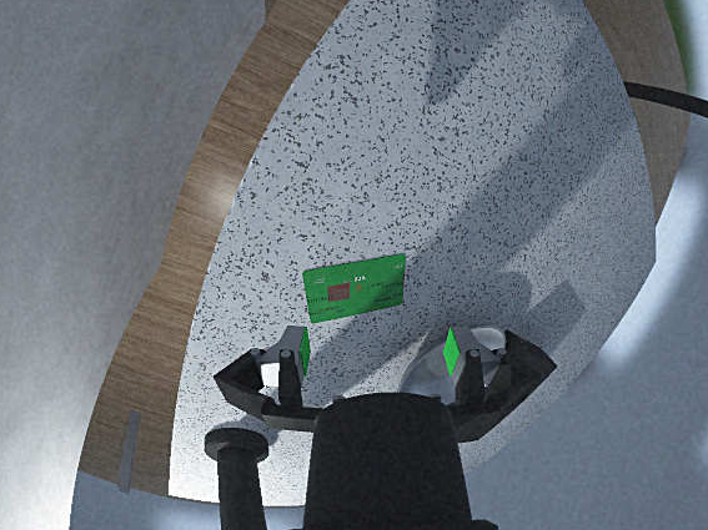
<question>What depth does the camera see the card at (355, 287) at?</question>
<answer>~234 mm</answer>
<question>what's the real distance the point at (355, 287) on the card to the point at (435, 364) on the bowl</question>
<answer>~168 mm</answer>
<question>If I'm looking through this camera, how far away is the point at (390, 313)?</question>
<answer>~262 mm</answer>
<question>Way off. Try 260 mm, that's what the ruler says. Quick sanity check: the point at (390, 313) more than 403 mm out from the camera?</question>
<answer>No</answer>
